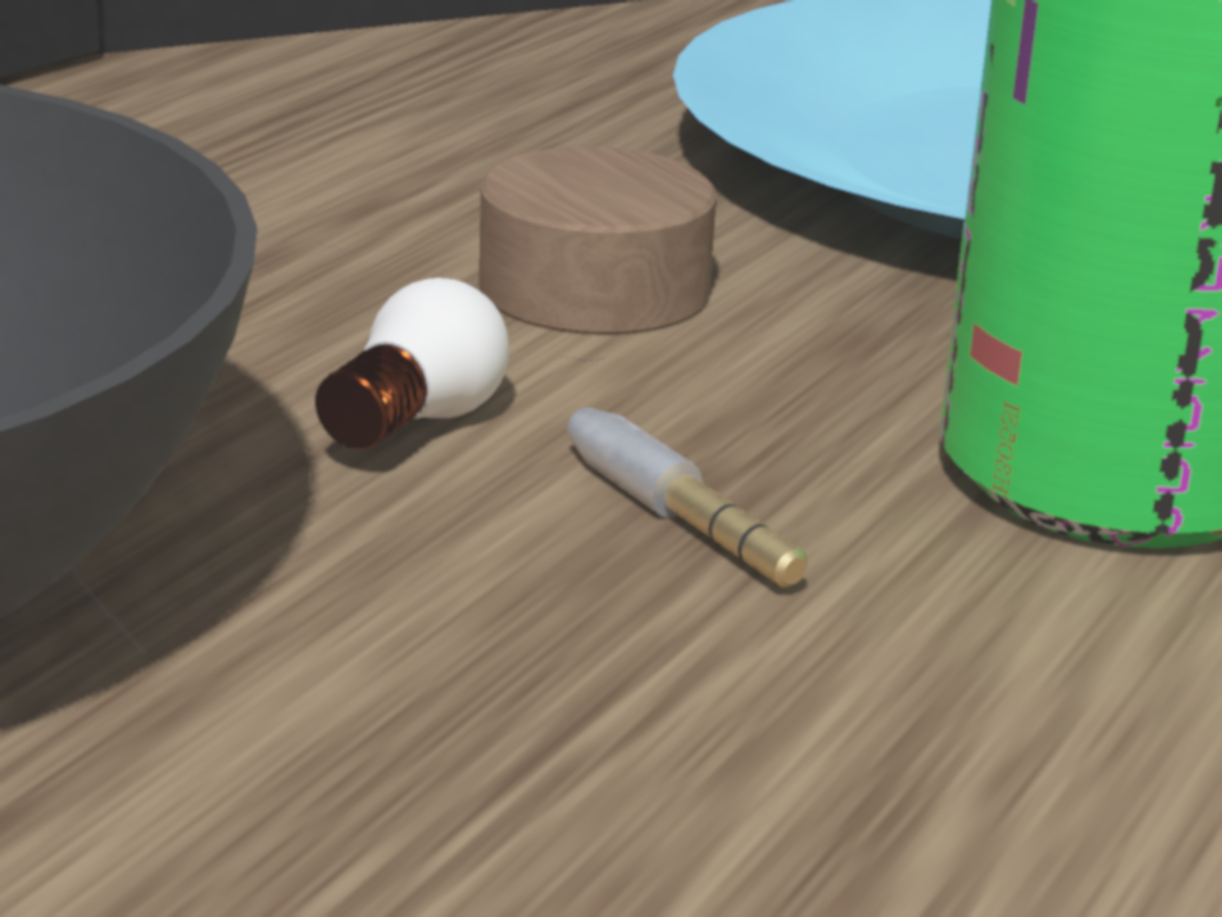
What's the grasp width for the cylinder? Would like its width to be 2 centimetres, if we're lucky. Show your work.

Distance from the camera ≈ 44.4 cm
Opposite edges: (479, 238), (713, 243)
Size in pixels = √((713 − 479)² + (243 − 238)²) = 234 px
Focal length ≈ 2350 px
Physical size = distance from the camera × size in pixels / focal length = 44.4 × 234 / 2350 = 4.4 cm
